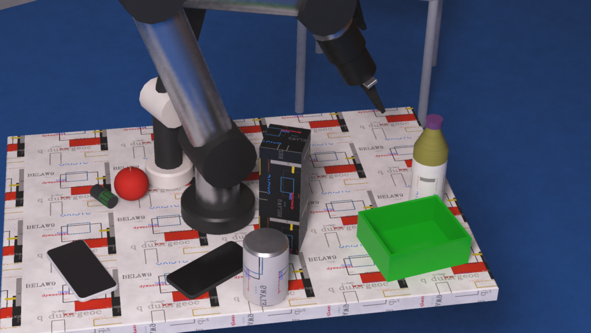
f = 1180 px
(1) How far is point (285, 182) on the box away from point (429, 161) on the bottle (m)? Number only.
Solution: 0.27
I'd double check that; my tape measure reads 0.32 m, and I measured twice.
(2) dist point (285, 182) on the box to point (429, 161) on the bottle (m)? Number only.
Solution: 0.32
